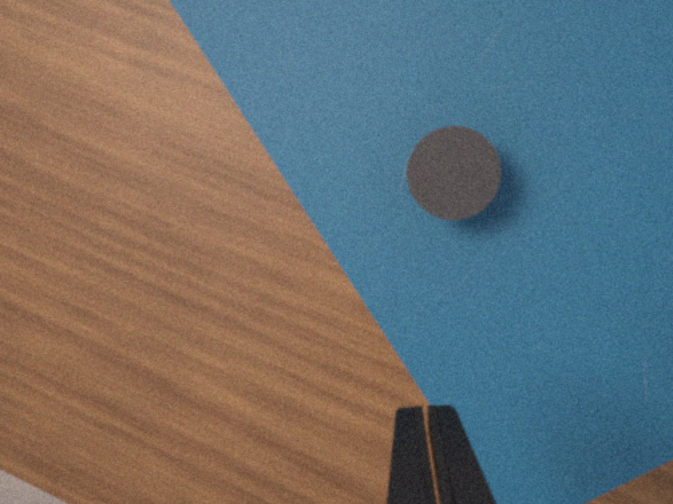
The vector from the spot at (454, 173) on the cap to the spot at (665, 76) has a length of 6.7 centimeters.
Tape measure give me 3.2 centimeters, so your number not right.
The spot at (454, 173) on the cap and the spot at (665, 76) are 3.2 centimeters apart.
